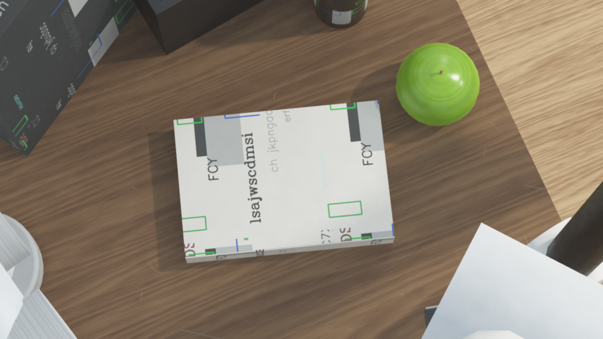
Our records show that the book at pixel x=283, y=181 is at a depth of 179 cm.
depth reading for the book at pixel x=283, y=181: 179 cm
